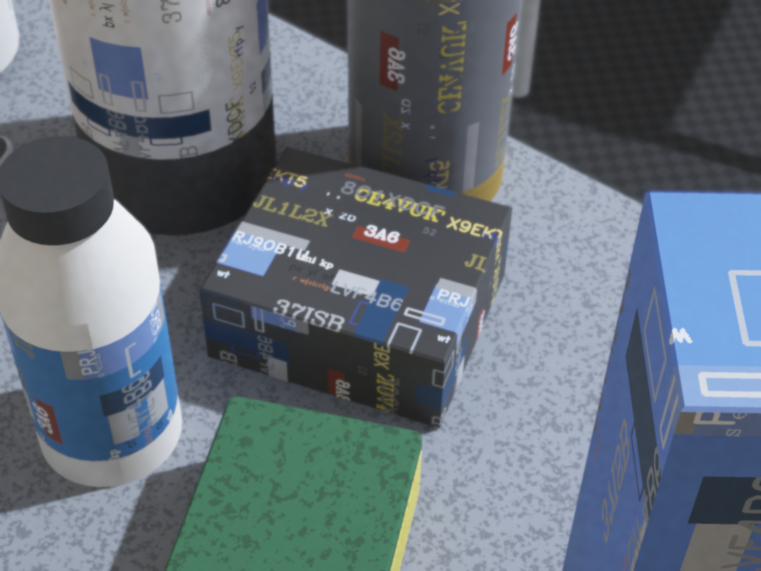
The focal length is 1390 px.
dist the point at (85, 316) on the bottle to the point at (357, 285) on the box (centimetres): 10.5
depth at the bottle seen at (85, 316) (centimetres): 39.2
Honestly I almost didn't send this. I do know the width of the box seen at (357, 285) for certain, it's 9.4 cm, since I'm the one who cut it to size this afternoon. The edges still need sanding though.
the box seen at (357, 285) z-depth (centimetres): 46.5
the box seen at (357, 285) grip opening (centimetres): 9.4
